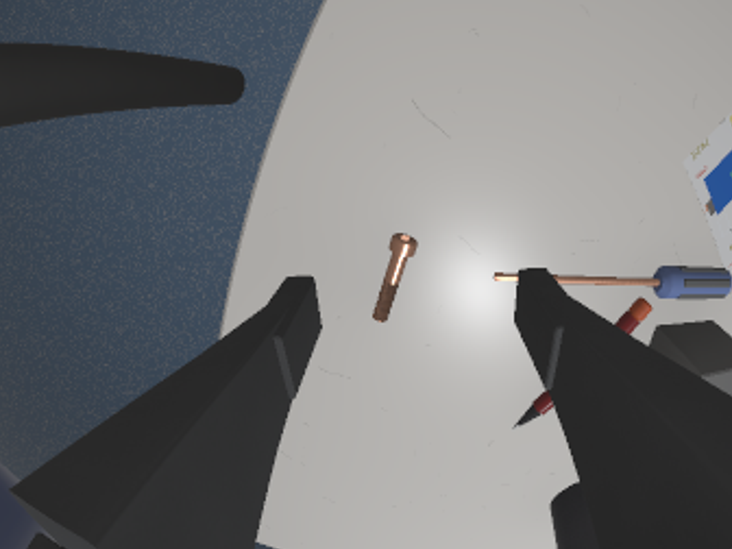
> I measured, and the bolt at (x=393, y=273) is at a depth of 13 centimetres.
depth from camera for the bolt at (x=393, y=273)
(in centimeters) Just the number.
13
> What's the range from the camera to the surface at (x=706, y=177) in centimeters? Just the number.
10
